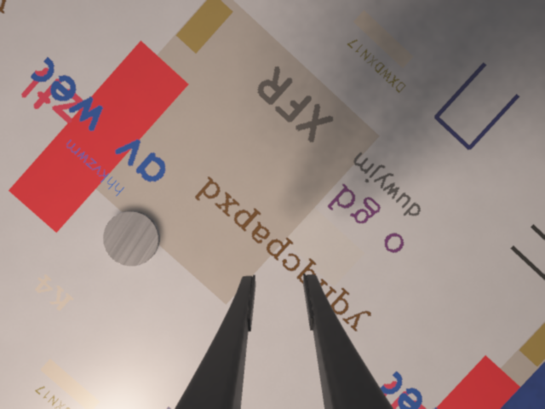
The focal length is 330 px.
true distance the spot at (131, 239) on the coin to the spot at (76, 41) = 0.079 m
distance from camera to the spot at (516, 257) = 0.133 m
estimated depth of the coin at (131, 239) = 0.129 m
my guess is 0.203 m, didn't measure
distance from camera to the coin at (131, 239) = 0.129 m
